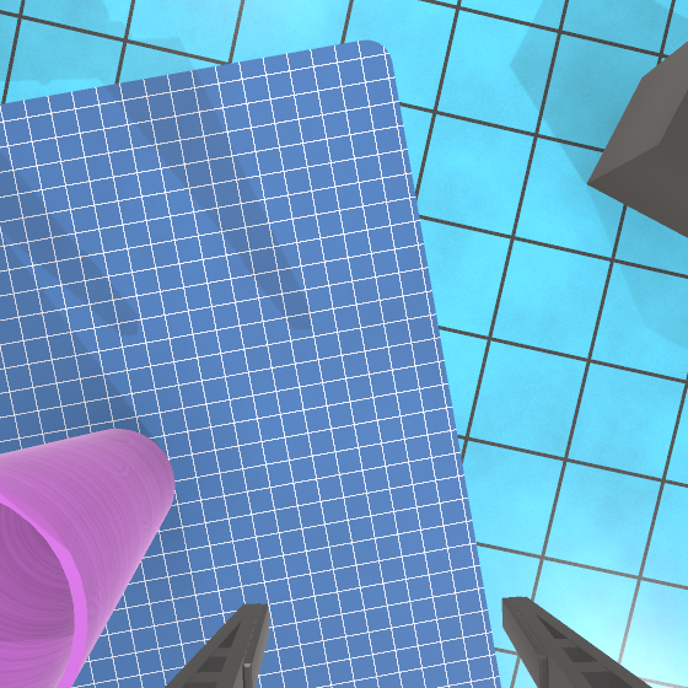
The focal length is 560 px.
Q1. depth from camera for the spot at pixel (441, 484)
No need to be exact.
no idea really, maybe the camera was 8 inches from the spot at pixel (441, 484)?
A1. 9 inches

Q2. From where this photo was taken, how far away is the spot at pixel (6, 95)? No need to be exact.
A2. 9 inches

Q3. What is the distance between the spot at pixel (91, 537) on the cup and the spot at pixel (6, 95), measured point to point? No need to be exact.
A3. 7 inches

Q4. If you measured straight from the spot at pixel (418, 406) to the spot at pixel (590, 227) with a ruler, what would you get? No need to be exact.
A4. 4 inches

